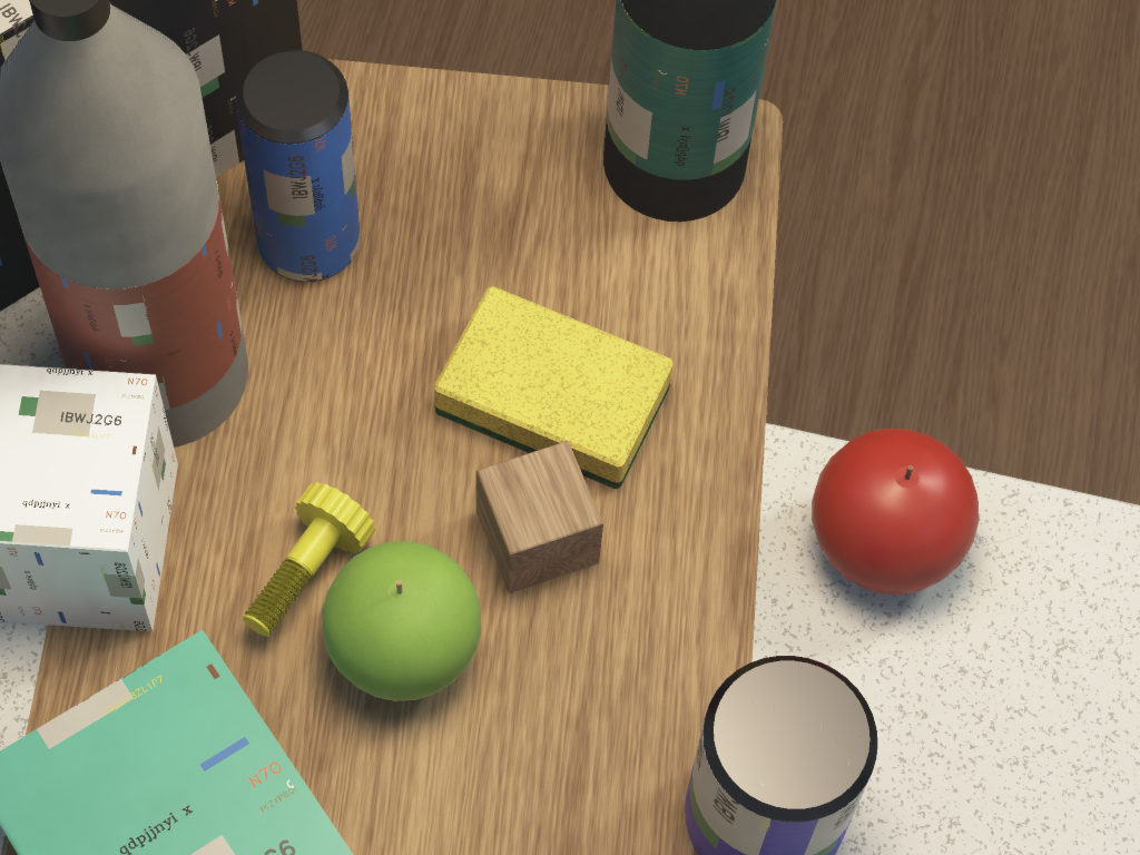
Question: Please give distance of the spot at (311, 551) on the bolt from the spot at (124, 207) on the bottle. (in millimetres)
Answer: About 214 millimeters

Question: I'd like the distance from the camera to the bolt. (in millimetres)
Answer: About 1129 millimeters

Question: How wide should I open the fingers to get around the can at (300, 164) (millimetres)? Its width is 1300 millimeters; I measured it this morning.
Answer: I think there's been a mix-up: it looks like 52 millimeters, not 1300 millimeters.

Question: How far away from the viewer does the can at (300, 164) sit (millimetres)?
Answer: About 1127 millimeters

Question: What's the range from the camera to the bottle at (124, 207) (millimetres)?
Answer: About 989 millimeters

